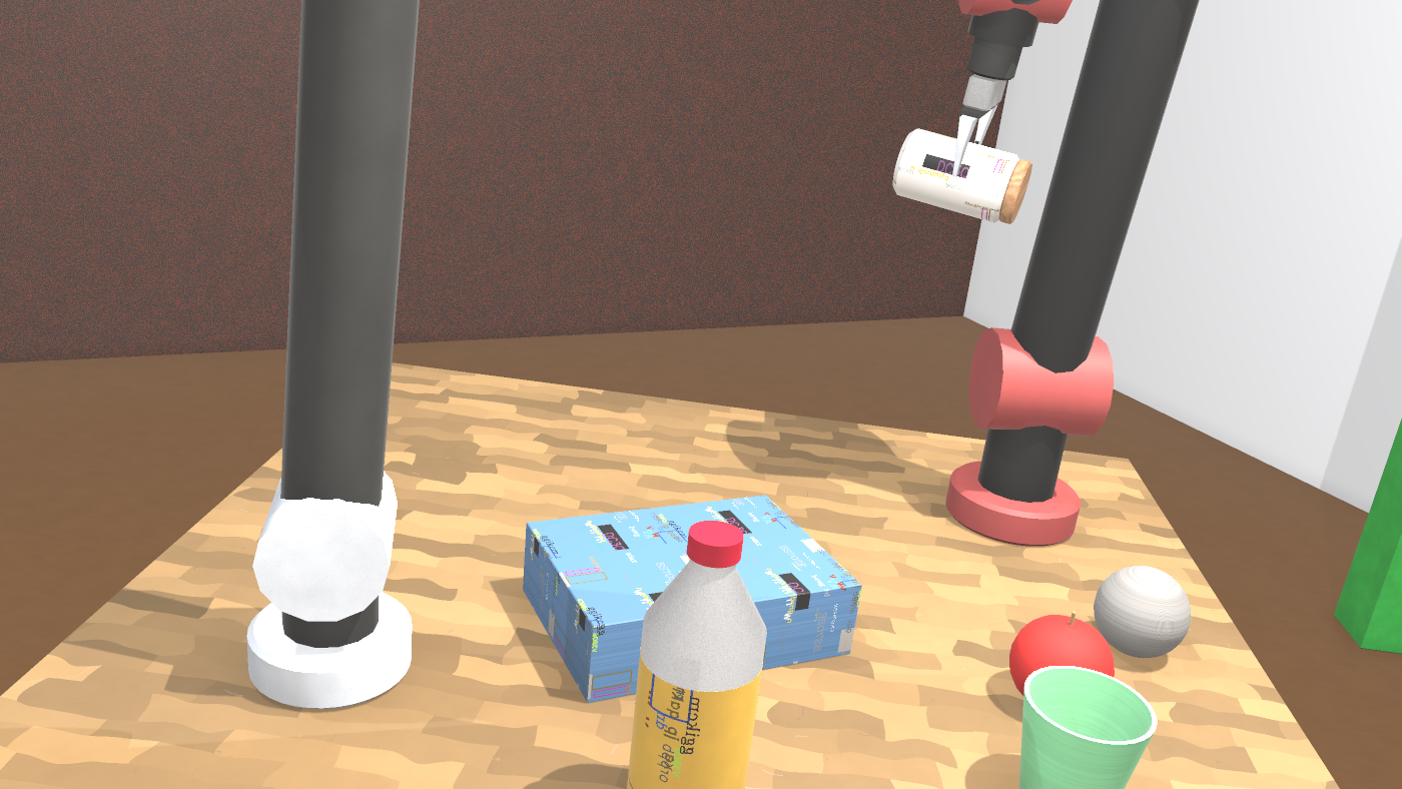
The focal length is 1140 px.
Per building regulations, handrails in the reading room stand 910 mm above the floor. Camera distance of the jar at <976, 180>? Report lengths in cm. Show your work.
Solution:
Real size ≈ 8.1 cm
Edge pixels: (951, 209), (971, 142)
Apparent size = √((971 − 951)² + (209 − 142)²) = 70 px
Distance from the camera = focal length × real size / apparent size = 1140 × 8.1 / 70 = 131.9 cm
